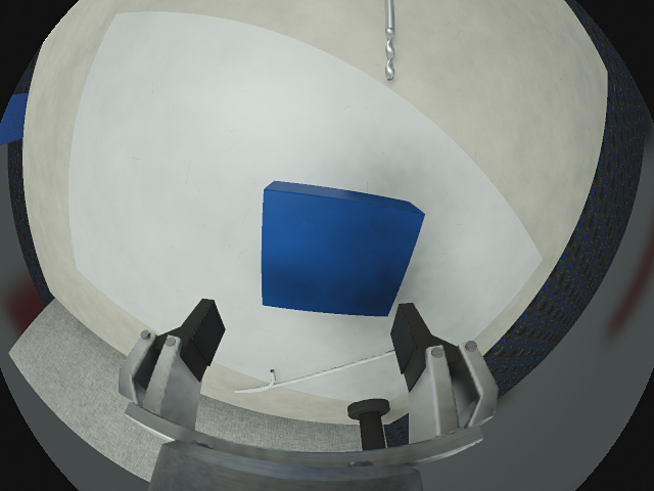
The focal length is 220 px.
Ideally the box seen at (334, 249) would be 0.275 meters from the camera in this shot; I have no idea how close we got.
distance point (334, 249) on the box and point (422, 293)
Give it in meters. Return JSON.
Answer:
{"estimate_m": 0.134}
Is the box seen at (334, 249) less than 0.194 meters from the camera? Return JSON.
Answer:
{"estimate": true}
